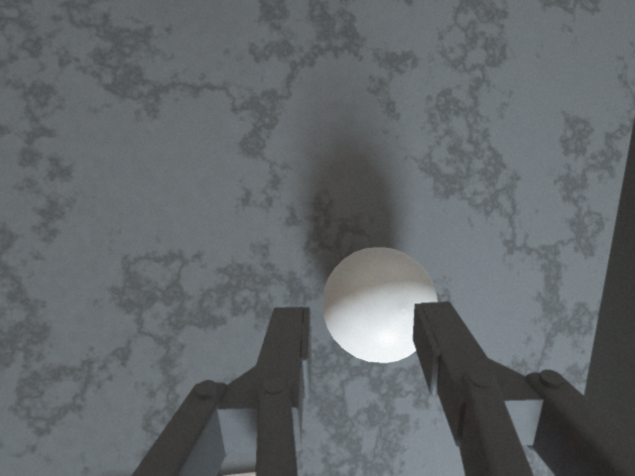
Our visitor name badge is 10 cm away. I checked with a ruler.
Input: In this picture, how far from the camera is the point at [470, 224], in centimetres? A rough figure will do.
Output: 25
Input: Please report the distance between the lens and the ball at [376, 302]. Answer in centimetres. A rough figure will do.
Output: 18
